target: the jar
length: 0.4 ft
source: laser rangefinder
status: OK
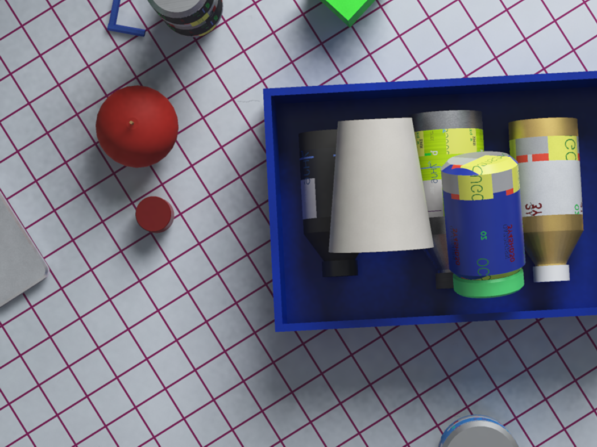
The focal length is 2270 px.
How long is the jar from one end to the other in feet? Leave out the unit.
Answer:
0.4
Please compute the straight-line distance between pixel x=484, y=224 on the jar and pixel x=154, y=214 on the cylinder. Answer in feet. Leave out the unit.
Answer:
1
